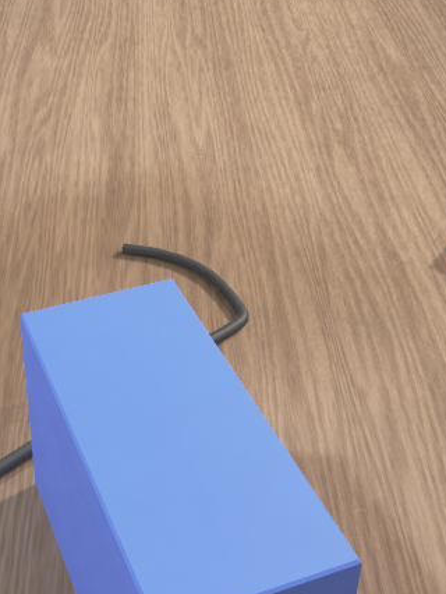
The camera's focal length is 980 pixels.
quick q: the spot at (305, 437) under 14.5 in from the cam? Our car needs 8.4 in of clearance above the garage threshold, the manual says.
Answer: No
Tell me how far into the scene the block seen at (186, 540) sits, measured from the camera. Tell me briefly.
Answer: It's about 11.5 in away.
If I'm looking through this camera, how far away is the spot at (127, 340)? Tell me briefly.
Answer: Estimated at 14.1 in.
